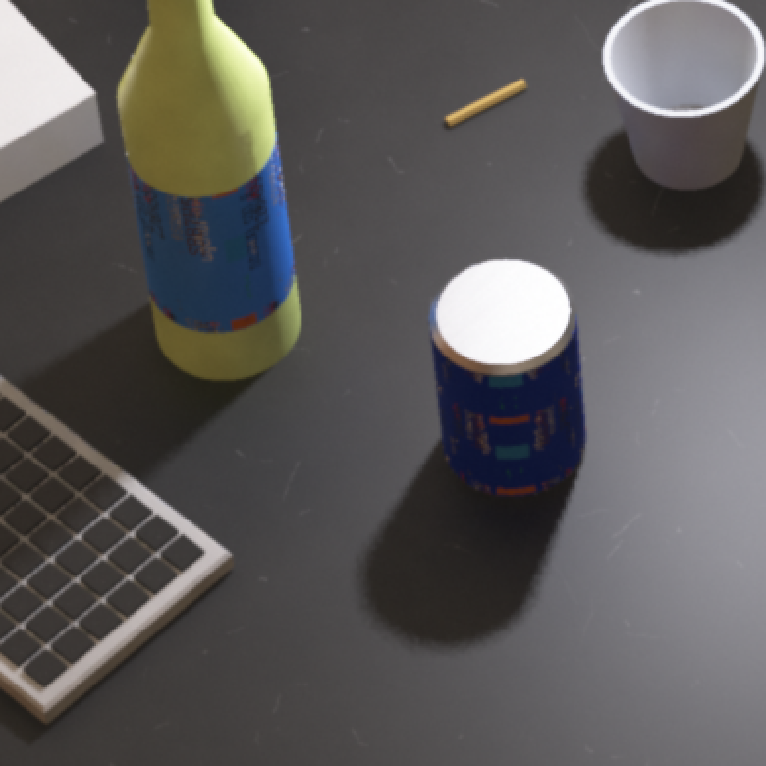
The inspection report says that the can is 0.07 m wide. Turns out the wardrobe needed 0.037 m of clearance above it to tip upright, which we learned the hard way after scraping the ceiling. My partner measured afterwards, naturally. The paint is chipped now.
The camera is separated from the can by 2.86 m.
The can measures 0.07 m across.
